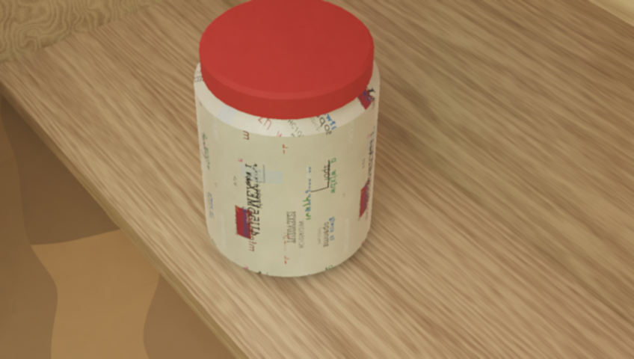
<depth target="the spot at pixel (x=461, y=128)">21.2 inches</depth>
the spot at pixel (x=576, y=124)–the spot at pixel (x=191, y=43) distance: 11.4 inches
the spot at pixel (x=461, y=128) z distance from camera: 21.2 inches
